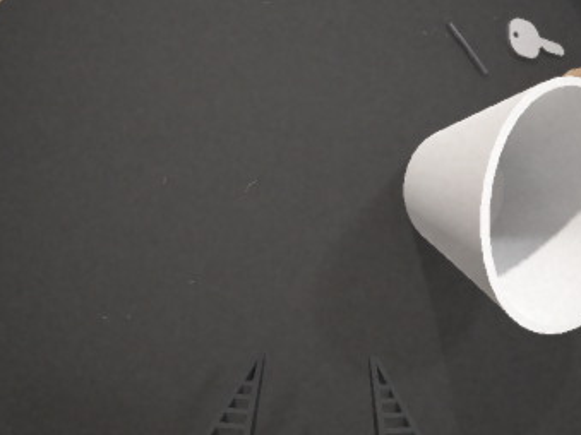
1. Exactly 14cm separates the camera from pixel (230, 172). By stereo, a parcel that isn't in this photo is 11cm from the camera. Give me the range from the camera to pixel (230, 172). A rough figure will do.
14cm
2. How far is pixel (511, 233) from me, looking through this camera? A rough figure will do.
14cm
